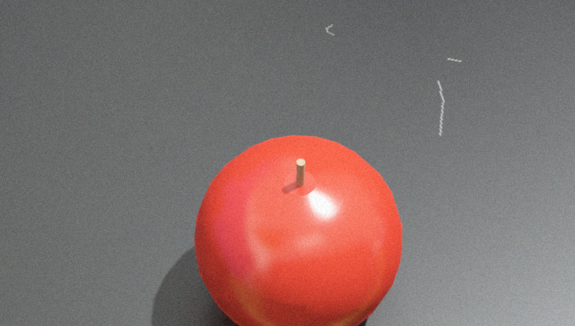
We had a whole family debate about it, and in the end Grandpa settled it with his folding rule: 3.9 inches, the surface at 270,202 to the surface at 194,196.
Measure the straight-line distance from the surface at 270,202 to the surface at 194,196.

3.9 inches.

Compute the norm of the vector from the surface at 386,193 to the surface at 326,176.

1.1 inches.

